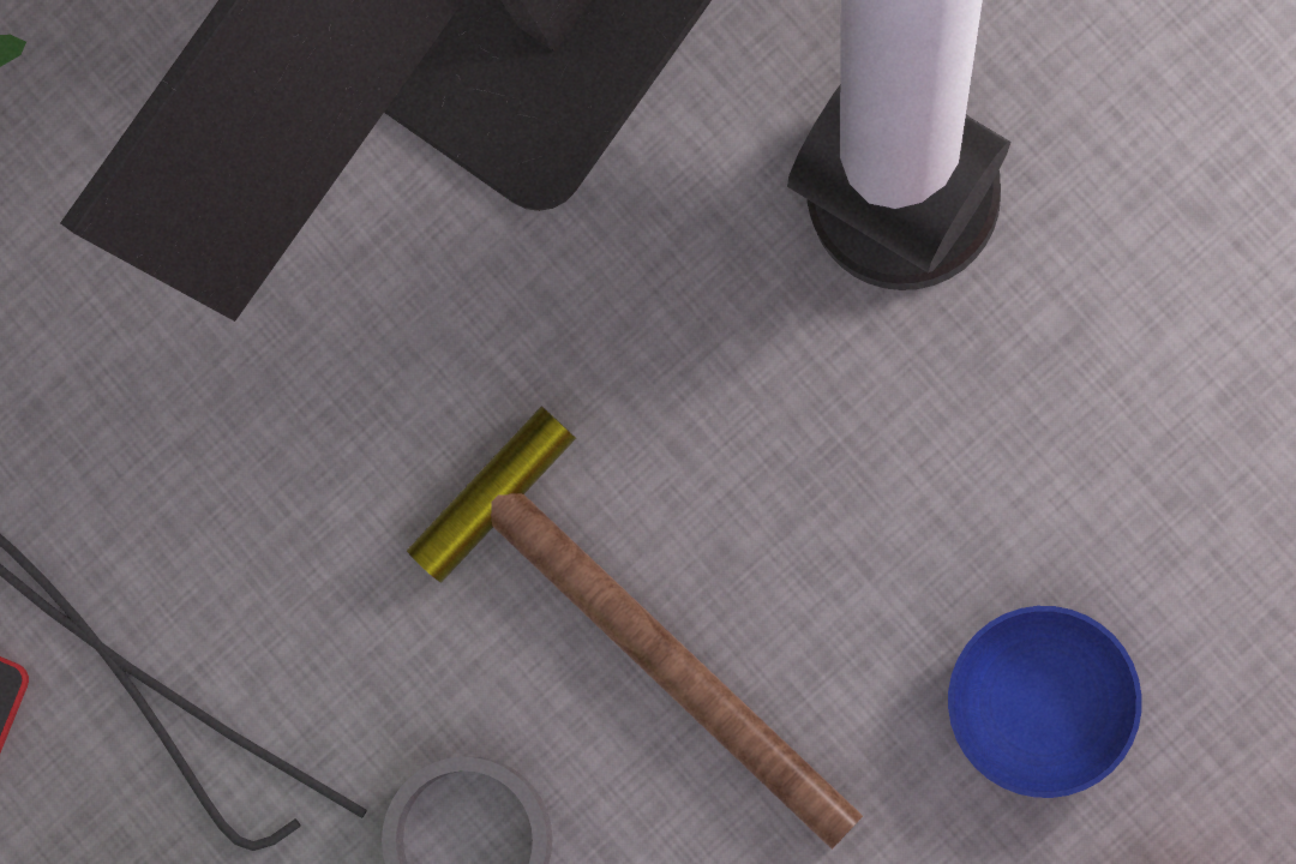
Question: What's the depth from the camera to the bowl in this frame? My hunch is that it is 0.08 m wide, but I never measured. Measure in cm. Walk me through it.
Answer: Physical size ≈ 10.2 cm
Edge pixels: (948, 702), (1140, 702)
Apparent size = 1140 − 948 = 192 px
Focal length ≈ 3370 px
Depth = focal length × physical size ÷ apparent size = 3370 × 10.2 ÷ 192 = 179.0 cm
